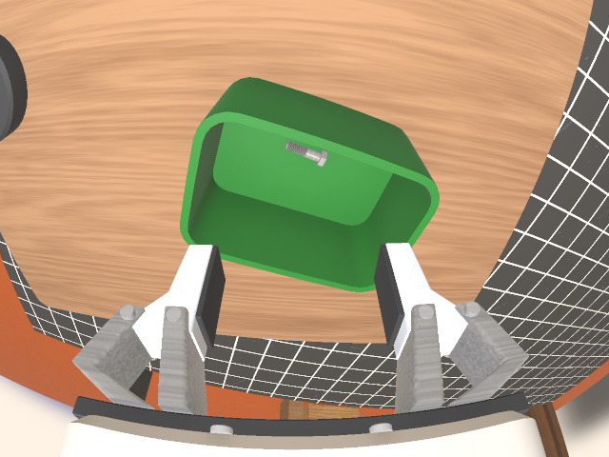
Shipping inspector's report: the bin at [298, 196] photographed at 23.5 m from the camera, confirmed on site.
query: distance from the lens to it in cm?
I think there's been a mix-up: it looks like 23.5 cm, not 23.5 m.

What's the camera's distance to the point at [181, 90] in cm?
Around 19 cm.

